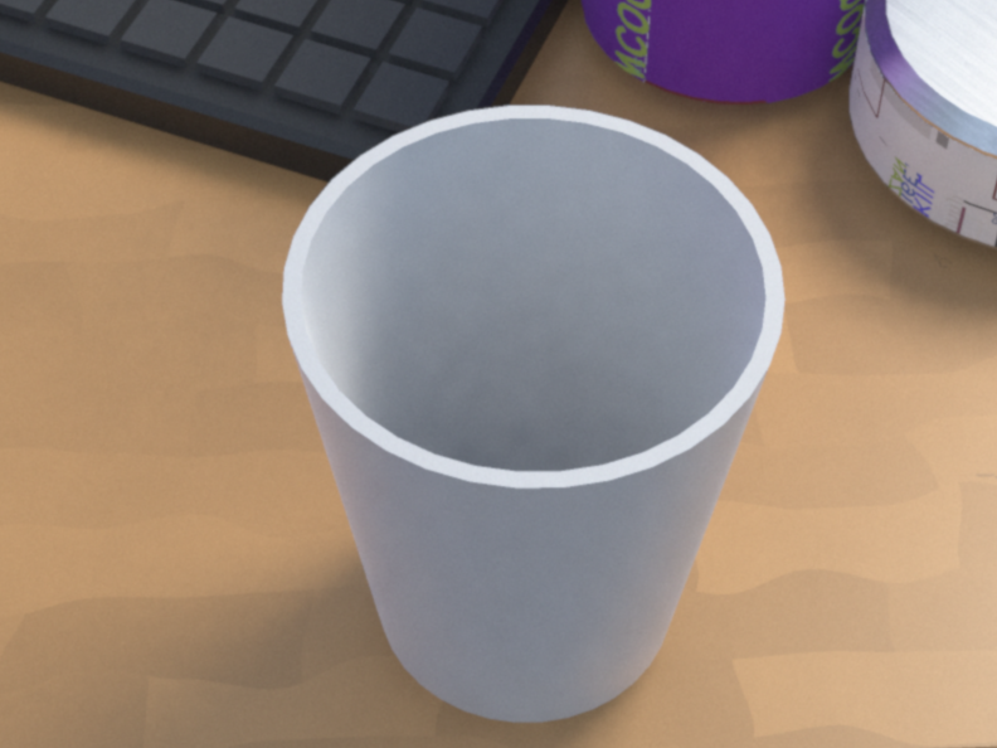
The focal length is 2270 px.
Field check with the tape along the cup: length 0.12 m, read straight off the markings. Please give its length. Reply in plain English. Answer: The longest visible dimension of the cup is 0.12 m.
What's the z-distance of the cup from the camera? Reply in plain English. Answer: In camera coordinates, the cup has a depth of 0.478 m.
